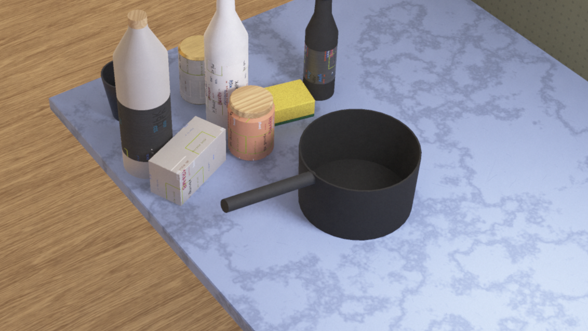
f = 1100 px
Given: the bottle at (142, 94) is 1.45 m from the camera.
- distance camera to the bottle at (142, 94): 1.45 m
